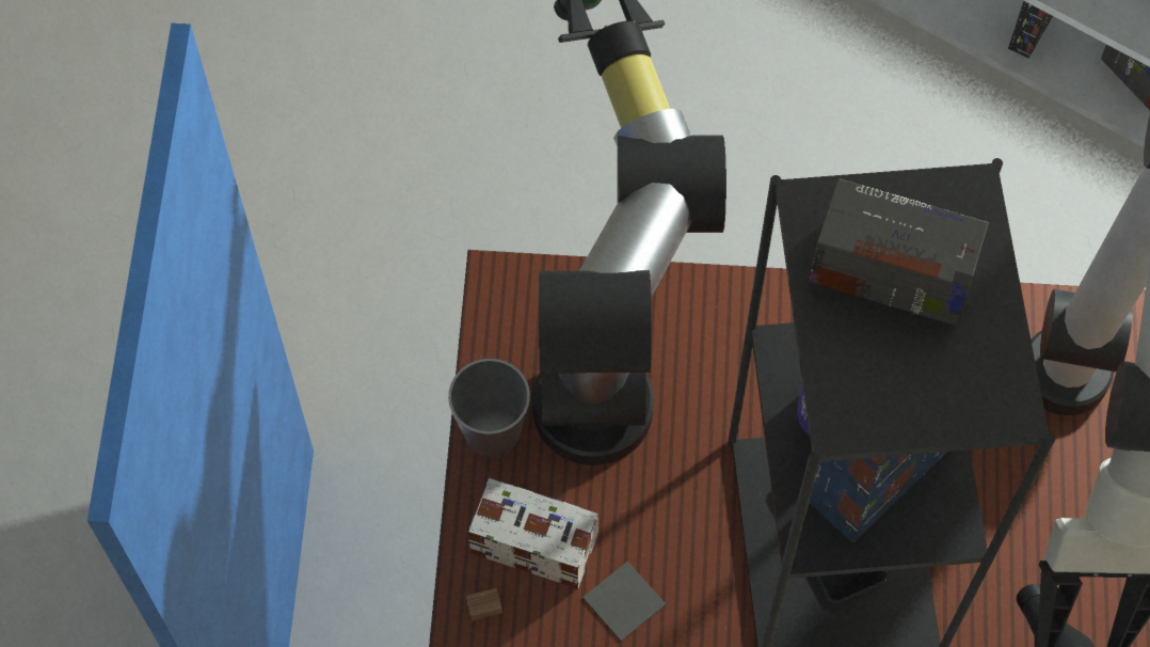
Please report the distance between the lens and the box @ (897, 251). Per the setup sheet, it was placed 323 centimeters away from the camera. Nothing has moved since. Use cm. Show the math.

Depth ≈ 323.0 cm (your figure)
There's nothing to calculate: the depth is 323.0 cm.
